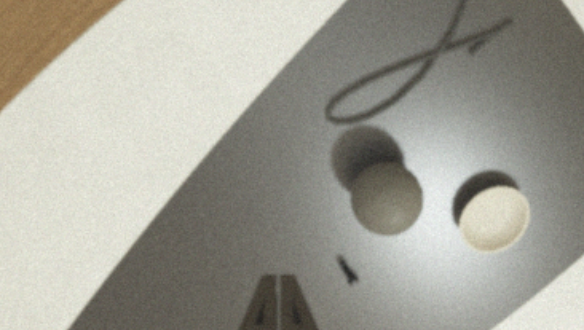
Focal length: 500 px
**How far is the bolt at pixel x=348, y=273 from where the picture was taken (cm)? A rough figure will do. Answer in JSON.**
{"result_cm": 51}

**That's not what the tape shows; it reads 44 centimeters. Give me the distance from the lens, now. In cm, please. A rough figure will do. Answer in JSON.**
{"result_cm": 44}

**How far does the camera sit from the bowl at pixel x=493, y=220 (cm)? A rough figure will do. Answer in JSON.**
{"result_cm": 42}

